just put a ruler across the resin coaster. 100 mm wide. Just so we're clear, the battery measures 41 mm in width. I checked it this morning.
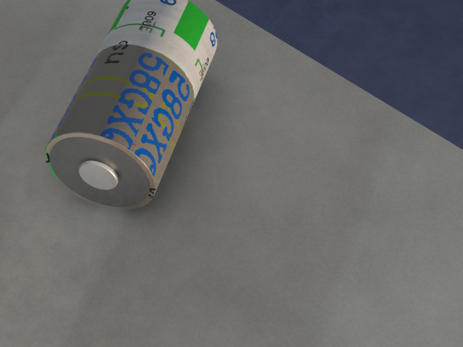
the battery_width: 41 mm
